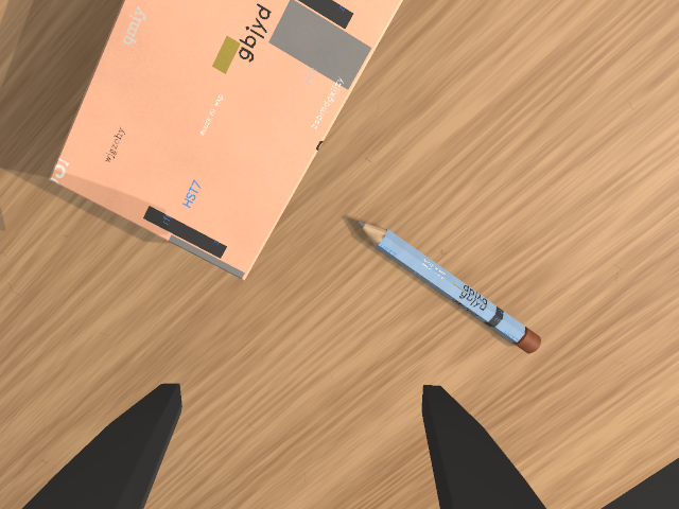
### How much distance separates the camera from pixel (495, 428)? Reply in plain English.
The depth is 29.1 cm.

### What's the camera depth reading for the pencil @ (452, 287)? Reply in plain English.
25.6 cm, roughly.

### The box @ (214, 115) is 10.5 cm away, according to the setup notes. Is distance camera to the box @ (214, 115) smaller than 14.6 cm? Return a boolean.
true

